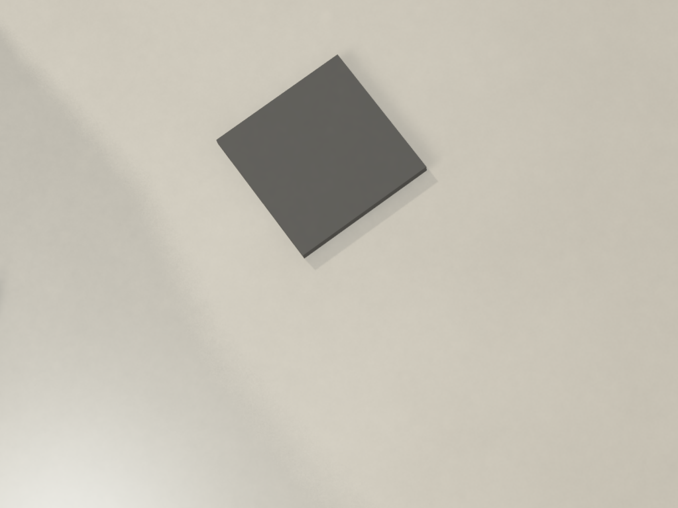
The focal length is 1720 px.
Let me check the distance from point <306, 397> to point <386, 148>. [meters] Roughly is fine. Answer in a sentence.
The distance is about 0.08 metres.
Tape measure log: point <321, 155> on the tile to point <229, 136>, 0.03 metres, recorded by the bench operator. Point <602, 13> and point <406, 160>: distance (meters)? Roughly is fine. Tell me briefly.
Straight line: 0.08 metres.
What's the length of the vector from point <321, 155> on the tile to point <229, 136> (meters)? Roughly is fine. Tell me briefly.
Based on your figure, 0.03 metres.
